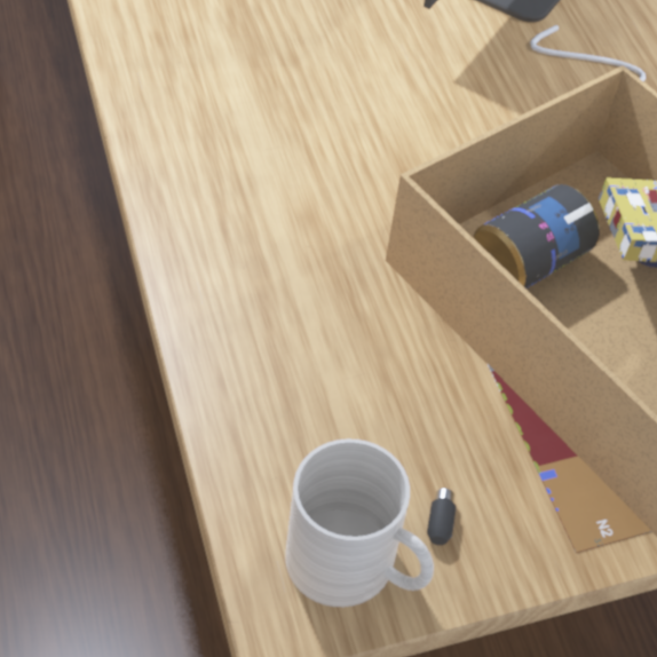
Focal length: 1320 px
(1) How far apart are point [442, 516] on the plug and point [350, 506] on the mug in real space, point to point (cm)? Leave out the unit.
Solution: 7.6
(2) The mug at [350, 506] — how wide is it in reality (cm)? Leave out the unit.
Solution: 9.7
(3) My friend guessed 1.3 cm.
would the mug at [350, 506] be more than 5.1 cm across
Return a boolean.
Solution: true
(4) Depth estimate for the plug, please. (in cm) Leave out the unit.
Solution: 108.8
